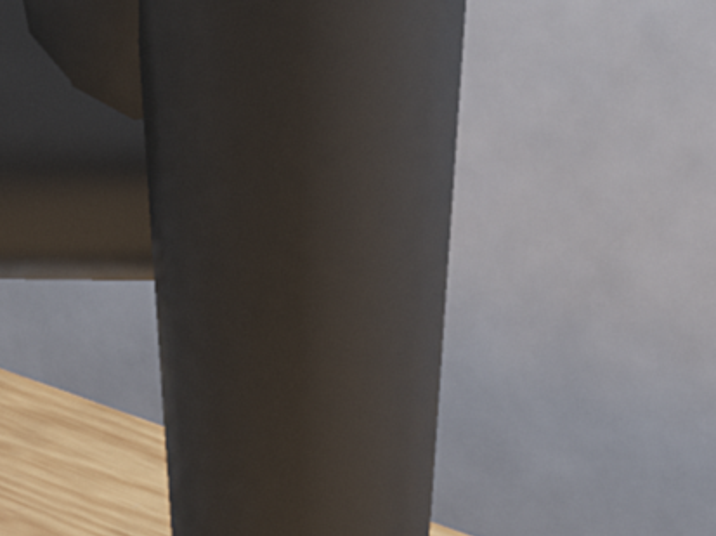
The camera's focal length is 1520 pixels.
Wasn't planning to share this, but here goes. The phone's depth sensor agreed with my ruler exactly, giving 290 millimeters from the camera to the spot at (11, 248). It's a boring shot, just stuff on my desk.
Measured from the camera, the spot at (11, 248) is 290 millimeters away.
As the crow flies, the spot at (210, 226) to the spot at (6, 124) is 46 millimeters.
